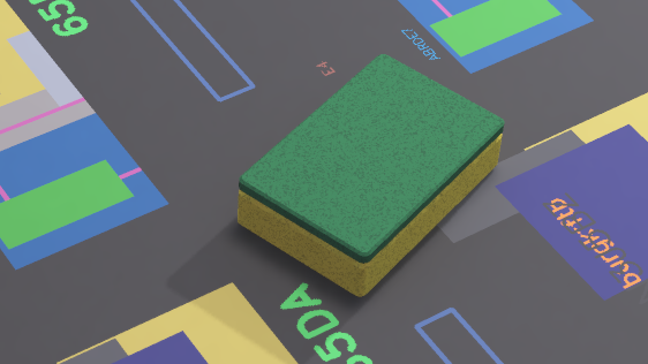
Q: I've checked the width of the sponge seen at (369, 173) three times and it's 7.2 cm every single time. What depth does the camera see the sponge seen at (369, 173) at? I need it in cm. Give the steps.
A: Physical size ≈ 7.2 cm (your figure)
Edge pixels: (313, 112), (429, 230)
Size in pixels = √((429 − 313)² + (230 − 112)²) = 165 px
Focal length ≈ 2040 px
Distance = focal length × physical size ÷ size in pixels = 2040 × 7.2 ÷ 165 = 89.0 cm
